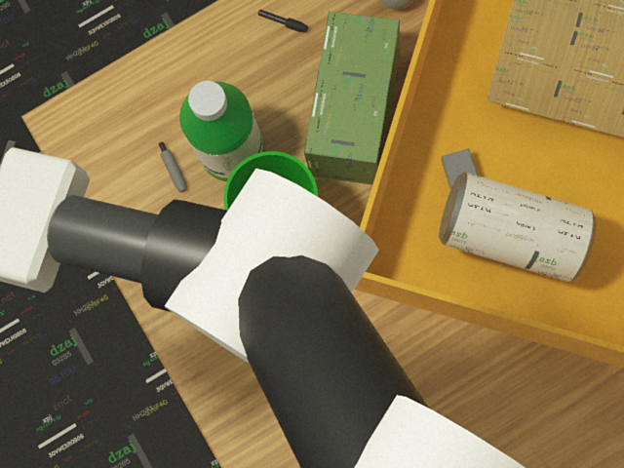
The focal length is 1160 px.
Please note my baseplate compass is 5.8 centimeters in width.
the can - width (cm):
6.5
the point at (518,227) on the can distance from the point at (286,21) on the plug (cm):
30.9
